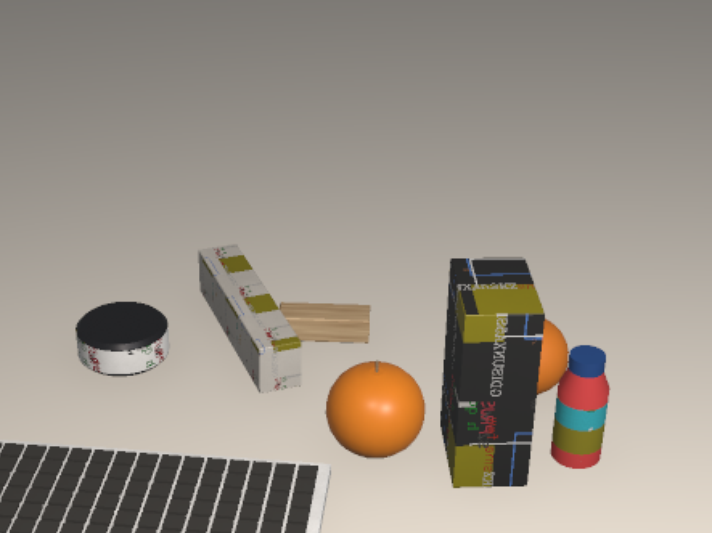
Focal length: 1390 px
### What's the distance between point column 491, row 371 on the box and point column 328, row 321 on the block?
0.273 m.

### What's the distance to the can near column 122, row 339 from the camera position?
1.272 m.

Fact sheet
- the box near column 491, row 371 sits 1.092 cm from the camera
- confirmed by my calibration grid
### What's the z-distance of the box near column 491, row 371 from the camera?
That 1.092 cm doesn't fit this picture. I'd estimate 1.092 m.

